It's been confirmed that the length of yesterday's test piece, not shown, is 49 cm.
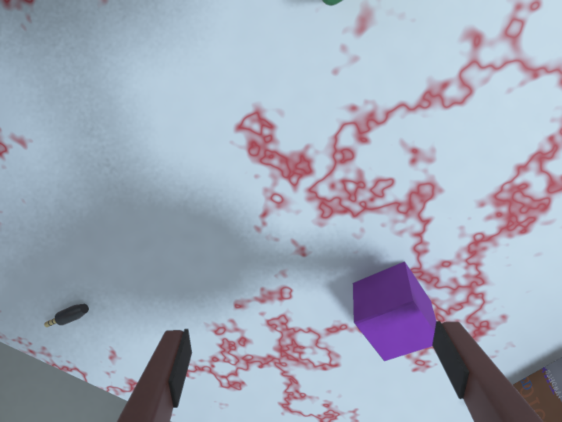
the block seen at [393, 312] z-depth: 16.3 cm.
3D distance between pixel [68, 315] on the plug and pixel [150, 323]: 4.6 cm.
